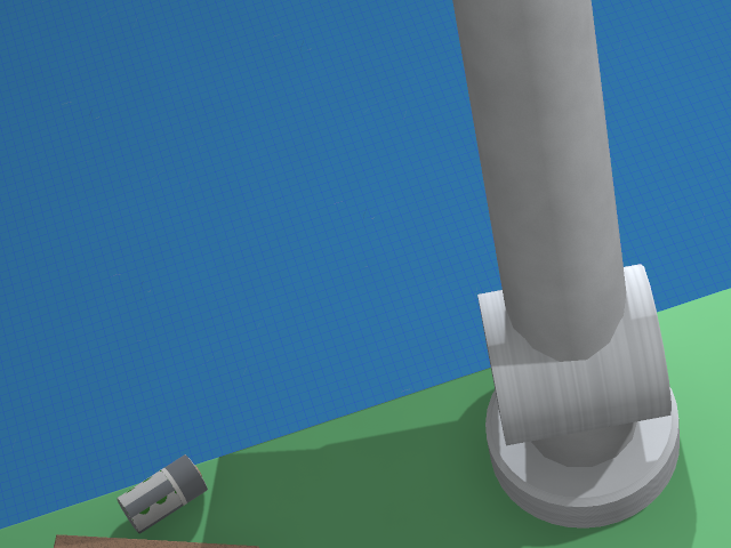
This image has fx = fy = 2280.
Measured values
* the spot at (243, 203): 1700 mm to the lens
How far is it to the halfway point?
850 mm

